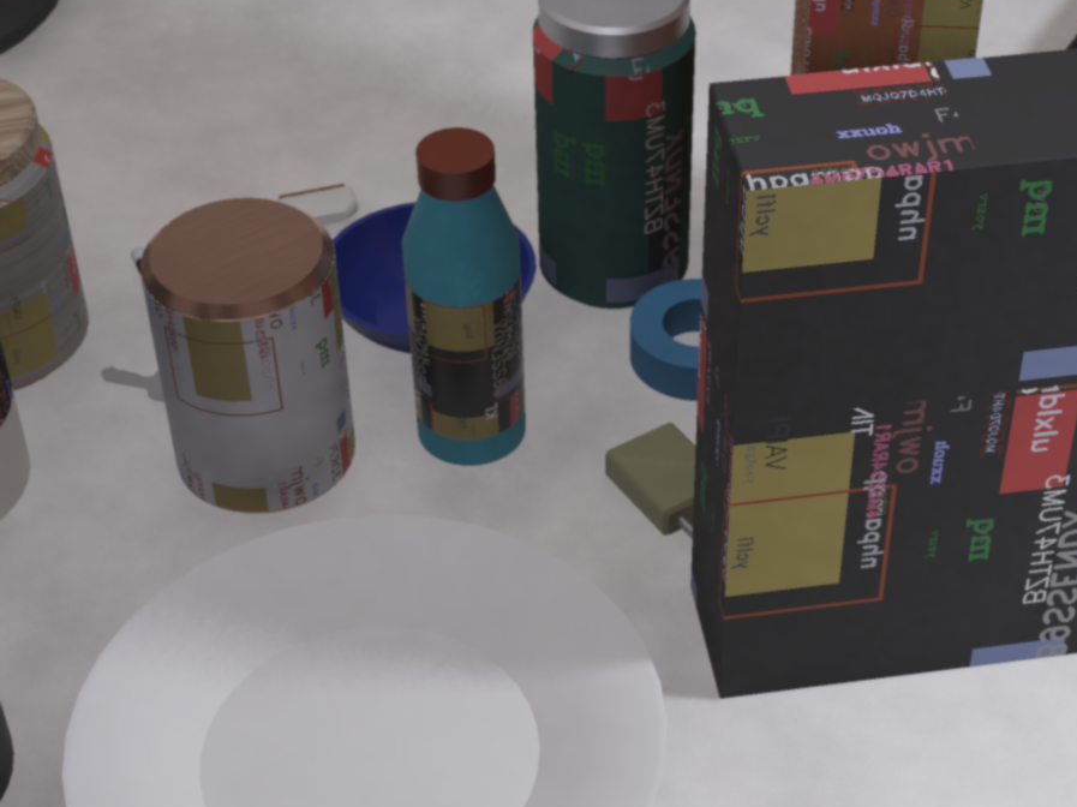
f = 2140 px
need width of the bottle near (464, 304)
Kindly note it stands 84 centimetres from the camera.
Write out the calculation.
Distance = 84.0 cm, as given
Edges: (406, 299), (519, 294)
Size in the image = √((519 - 406)² + (299 - 294)²) = 113 px
Actual size = distance · size in the image / focal length = 84.0 · 113 / 2140 = 4.4 cm
